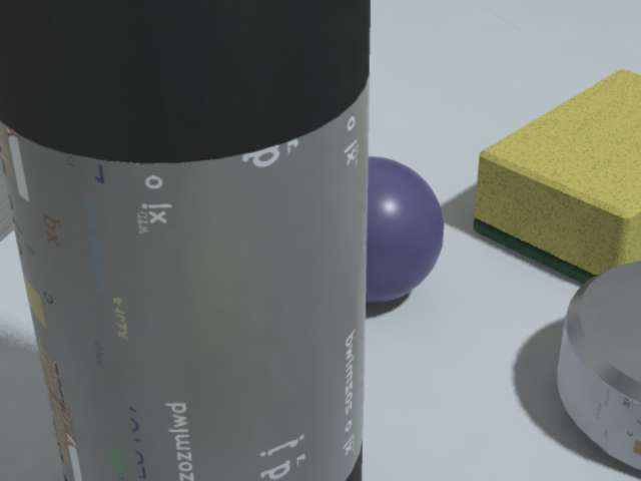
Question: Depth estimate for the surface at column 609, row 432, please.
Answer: I'd say 13.9 inches.

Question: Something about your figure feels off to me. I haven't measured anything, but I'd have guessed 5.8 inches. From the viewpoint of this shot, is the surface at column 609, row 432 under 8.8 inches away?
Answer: no

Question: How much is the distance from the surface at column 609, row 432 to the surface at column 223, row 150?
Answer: It's about 7.6 inches.

